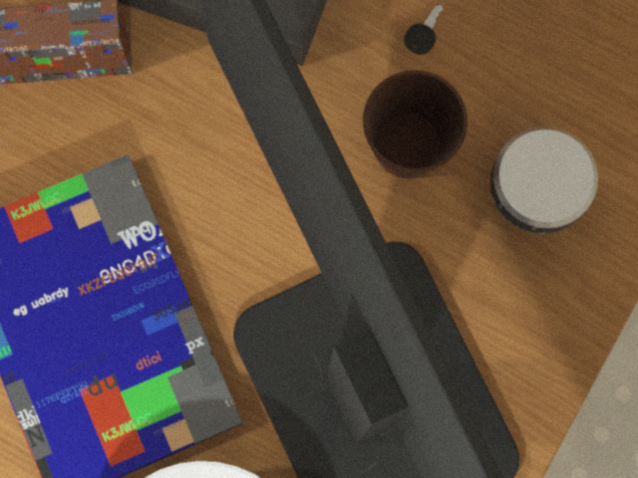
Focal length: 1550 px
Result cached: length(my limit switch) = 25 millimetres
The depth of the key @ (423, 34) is 1317 millimetres.
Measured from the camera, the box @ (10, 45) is 1223 millimetres away.
